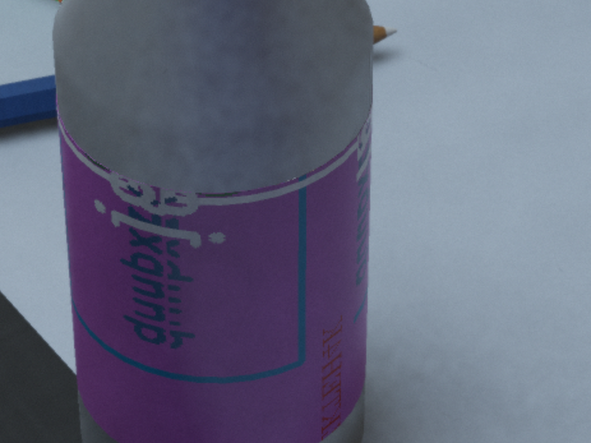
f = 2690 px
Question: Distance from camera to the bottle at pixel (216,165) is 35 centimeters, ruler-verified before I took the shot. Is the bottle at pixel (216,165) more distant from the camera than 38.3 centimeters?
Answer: no

